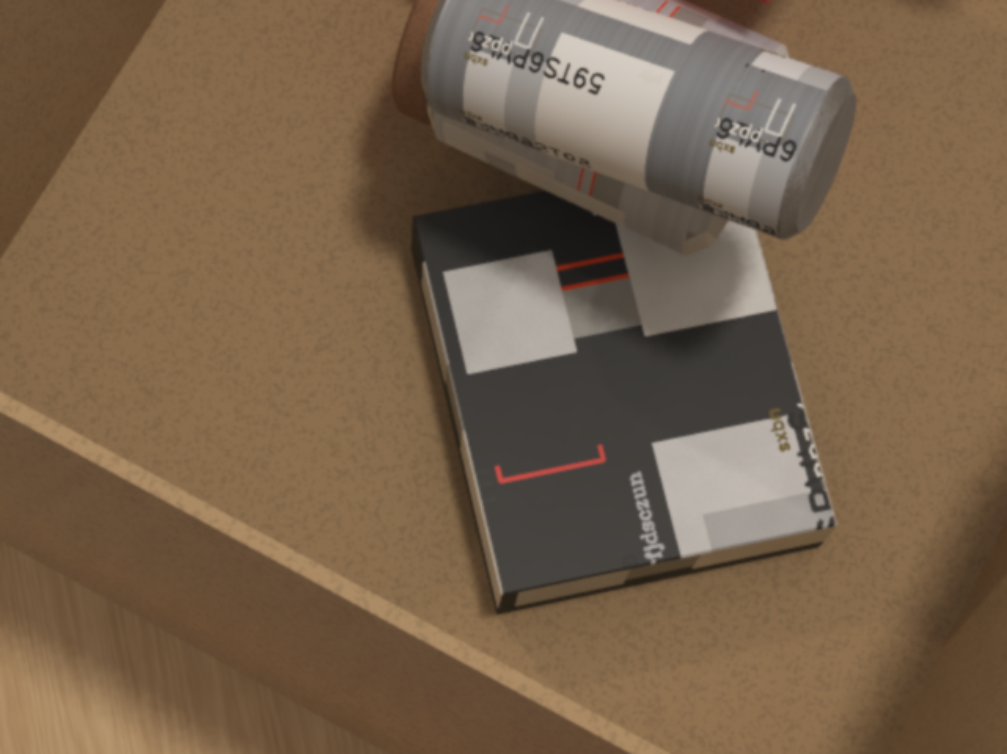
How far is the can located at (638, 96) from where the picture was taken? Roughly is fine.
around 62 cm
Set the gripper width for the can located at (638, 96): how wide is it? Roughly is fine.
around 5 cm
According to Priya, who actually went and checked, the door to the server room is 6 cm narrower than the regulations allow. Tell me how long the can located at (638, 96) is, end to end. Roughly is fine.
around 14 cm
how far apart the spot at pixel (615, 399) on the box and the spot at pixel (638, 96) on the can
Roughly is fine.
around 14 cm
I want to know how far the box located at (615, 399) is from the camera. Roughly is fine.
around 73 cm
